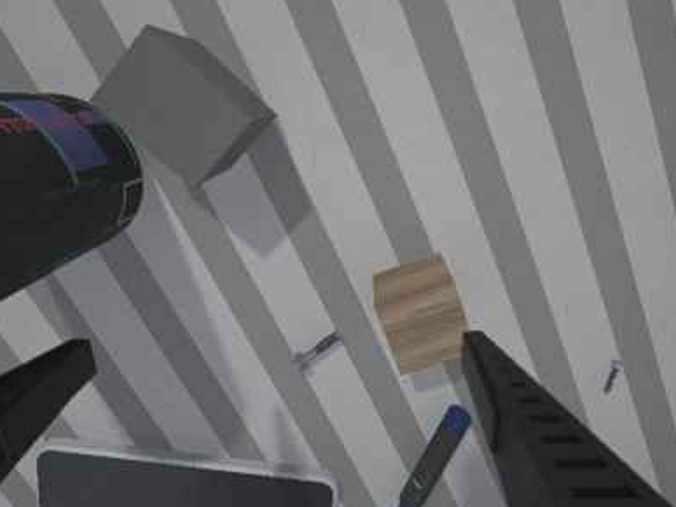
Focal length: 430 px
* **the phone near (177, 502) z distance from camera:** 24.9cm
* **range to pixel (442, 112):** 17.6cm
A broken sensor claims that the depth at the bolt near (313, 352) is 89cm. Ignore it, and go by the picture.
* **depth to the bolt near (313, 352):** 21.3cm
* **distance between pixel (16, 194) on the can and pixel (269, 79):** 9.7cm
